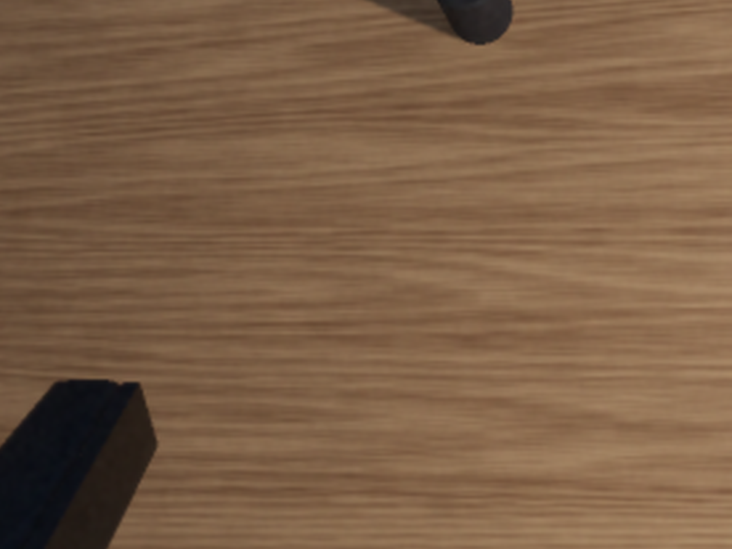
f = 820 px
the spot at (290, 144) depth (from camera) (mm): 293
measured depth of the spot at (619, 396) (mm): 263
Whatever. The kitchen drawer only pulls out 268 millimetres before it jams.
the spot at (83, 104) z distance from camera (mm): 314
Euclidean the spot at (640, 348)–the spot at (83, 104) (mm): 217
